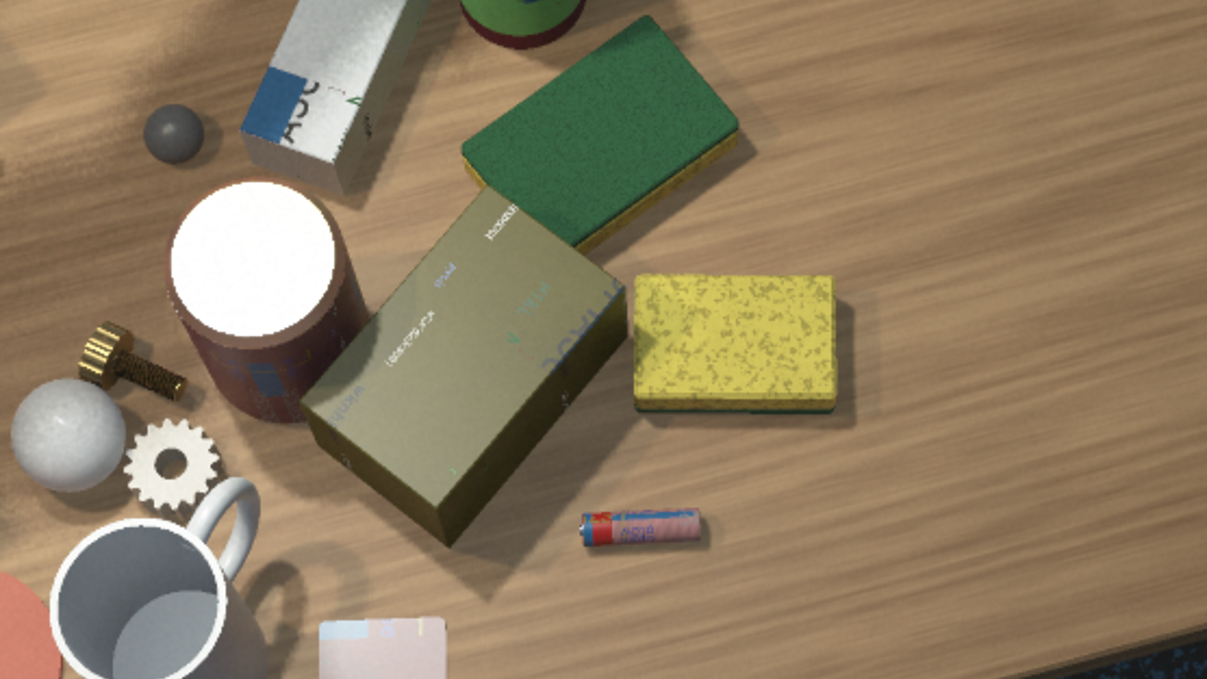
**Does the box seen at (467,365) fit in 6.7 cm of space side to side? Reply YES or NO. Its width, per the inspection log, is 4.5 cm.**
YES

